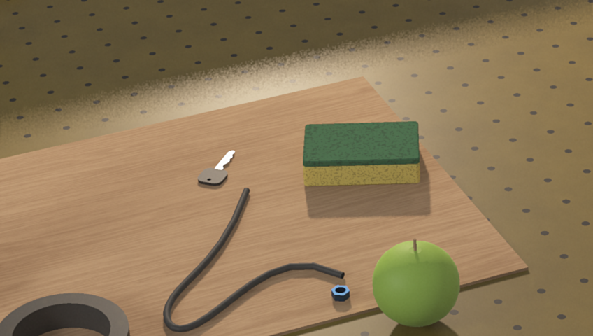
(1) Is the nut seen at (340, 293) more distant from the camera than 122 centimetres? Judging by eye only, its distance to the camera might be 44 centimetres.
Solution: yes
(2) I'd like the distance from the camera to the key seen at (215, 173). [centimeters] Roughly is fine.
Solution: 163 centimetres
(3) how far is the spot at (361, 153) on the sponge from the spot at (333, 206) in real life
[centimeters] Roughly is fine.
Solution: 6 centimetres
